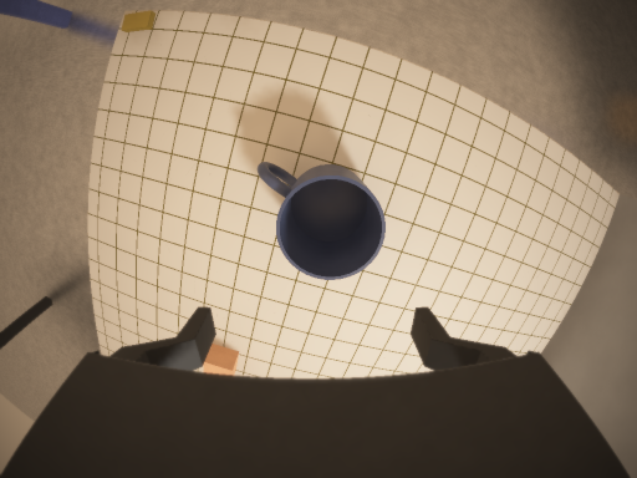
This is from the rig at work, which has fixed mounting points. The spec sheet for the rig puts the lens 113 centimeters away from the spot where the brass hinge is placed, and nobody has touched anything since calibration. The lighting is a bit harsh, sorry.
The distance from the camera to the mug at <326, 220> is 32 centimeters.
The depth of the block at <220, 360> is 36 centimeters.
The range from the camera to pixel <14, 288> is 149 centimeters.
